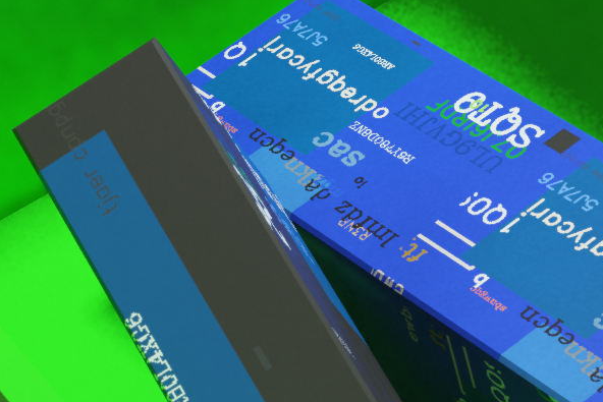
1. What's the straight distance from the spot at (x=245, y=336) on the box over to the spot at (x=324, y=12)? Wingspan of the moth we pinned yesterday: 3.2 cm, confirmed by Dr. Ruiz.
13.4 cm
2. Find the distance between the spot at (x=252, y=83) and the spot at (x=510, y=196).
6.4 cm
